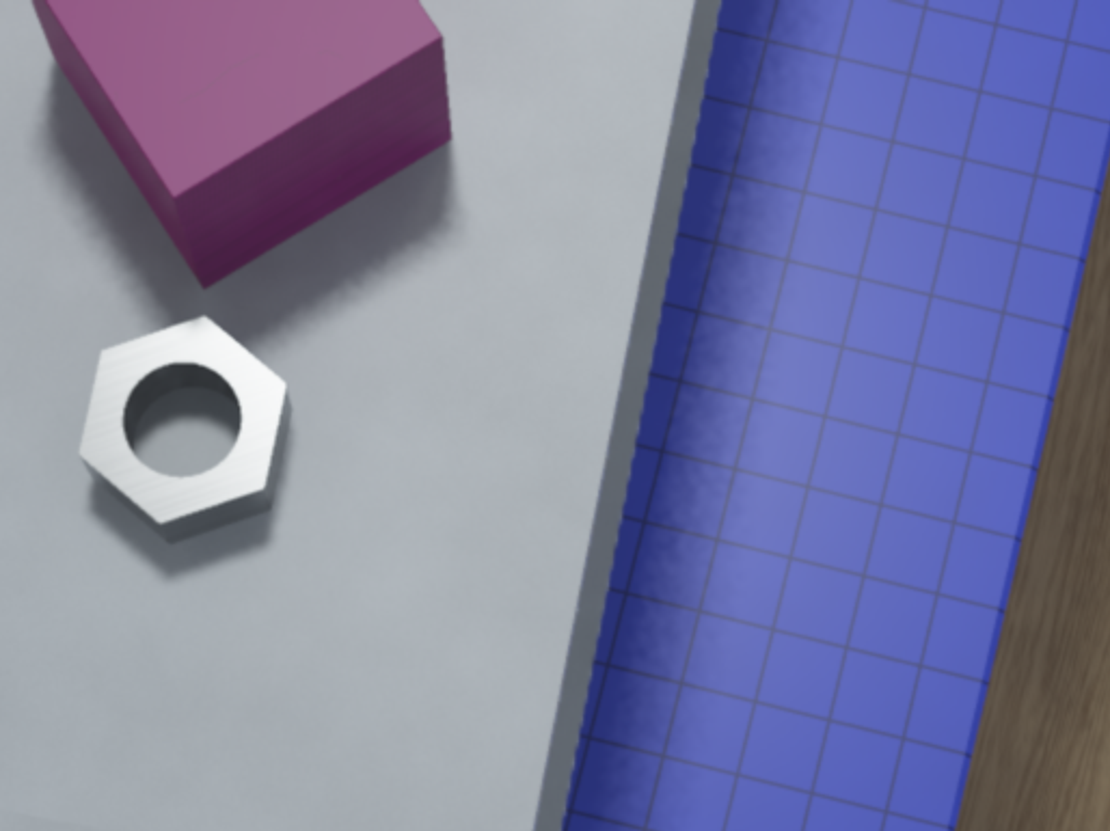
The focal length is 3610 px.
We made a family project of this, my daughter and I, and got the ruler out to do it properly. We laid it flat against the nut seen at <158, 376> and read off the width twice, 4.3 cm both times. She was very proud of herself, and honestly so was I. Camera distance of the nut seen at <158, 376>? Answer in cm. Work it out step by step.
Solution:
Physical size = 4.3 cm (from the question)
Endpoints: (86, 465), (288, 396)
Apparent size = √((288 - 86)² + (465 - 396)²) = 213 px
Depth = focal length · physical size / apparent size = 3610 · 4.3 / 213 = 72.9 cm
